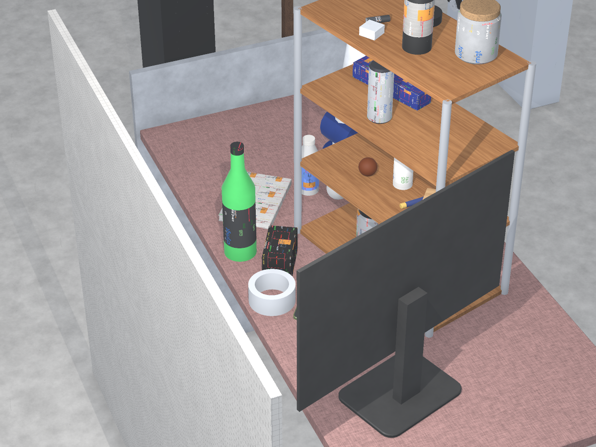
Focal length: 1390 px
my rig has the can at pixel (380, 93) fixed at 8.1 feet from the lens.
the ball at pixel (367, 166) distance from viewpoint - 8.7 feet.
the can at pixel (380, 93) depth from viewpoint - 8.1 feet.
